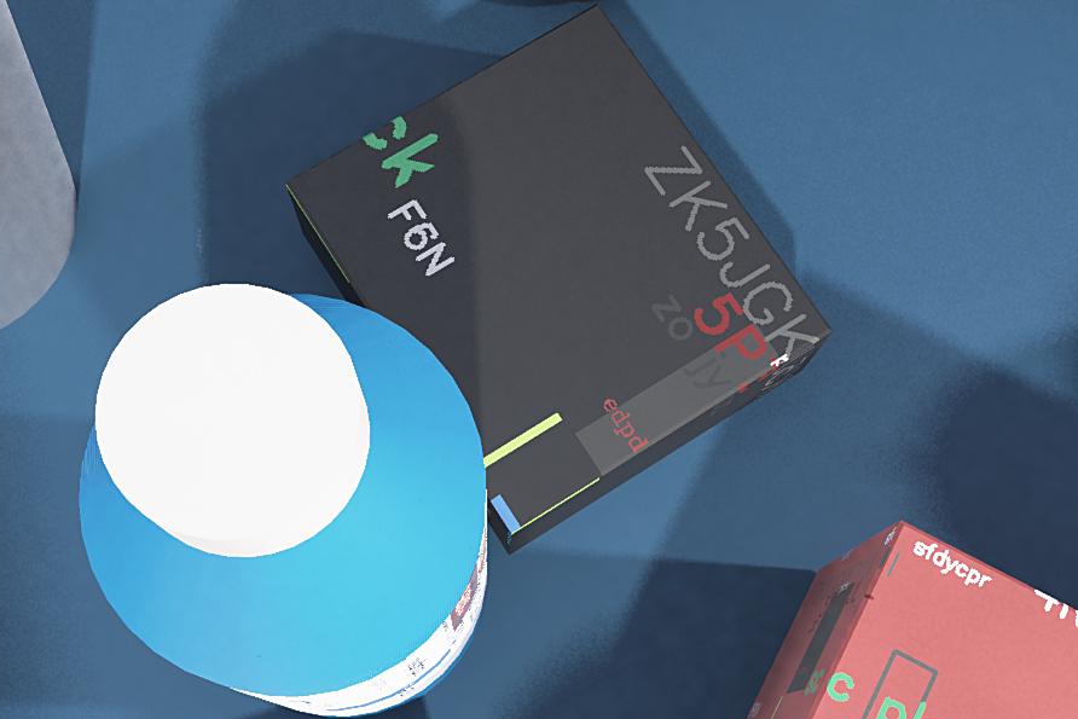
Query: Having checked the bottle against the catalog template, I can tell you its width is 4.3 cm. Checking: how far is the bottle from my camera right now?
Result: approximately 11.8 cm
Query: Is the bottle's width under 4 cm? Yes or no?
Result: no
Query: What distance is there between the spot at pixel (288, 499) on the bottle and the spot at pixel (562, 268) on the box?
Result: approximately 10.4 cm
